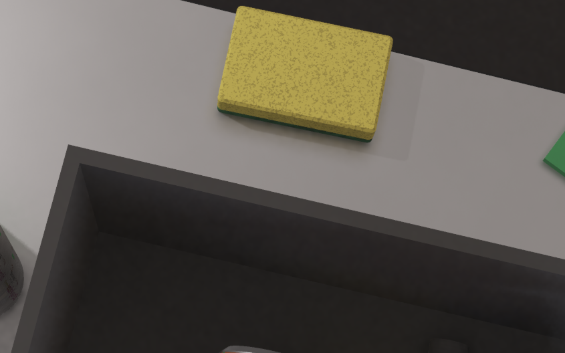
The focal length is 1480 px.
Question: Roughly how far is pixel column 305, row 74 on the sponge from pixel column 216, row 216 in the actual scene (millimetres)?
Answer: 163

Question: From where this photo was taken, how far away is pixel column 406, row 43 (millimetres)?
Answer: 1741

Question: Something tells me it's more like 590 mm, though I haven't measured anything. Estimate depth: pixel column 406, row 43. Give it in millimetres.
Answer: 1741

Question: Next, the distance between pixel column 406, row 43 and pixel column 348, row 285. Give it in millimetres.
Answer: 831

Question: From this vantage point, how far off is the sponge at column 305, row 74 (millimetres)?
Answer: 974

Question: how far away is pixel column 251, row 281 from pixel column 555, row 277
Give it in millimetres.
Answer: 228

